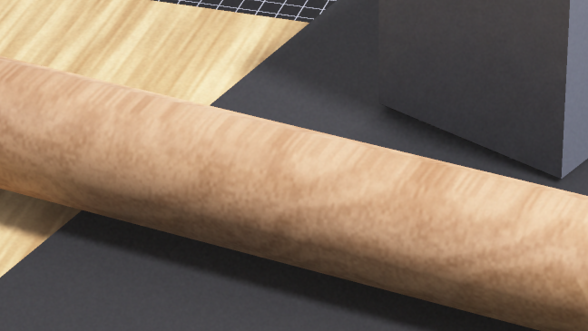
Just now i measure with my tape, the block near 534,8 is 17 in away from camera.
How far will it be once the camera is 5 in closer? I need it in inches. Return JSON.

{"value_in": 12}

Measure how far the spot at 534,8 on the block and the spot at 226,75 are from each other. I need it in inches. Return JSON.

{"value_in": 3.4}

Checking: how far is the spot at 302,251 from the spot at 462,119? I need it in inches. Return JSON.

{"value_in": 2.4}

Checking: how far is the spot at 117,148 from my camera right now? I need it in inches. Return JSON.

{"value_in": 16.7}

